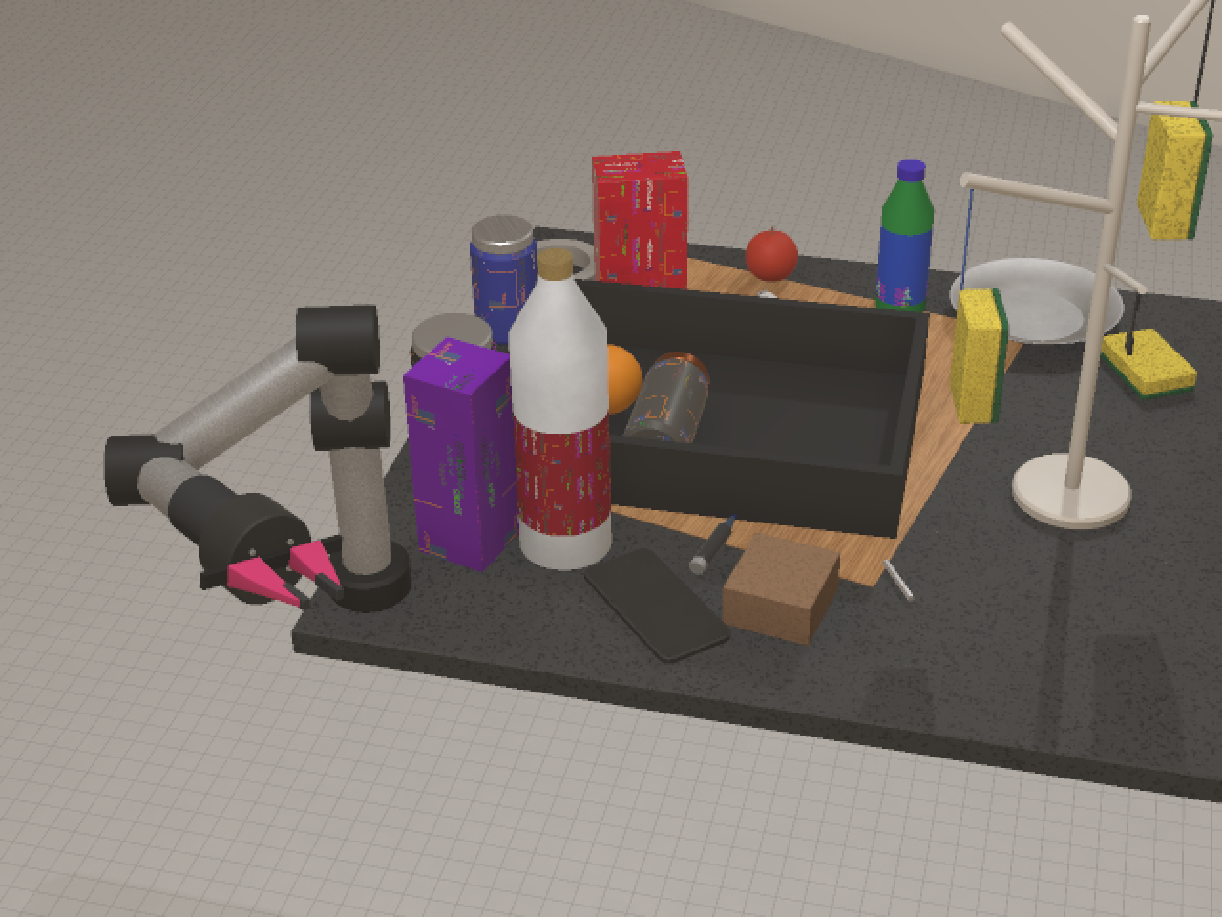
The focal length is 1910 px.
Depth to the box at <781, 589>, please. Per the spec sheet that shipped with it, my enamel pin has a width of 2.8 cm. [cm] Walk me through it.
Real span ≈ 9.3 cm
Opposite edges: (731, 575), (831, 601)
Span in the image = √((831 − 731)² + (601 − 575)²) = 103 px
Distance from the camera = focal length × real span ÷ span in the image = 1910 × 9.3 ÷ 103 = 172.5 cm
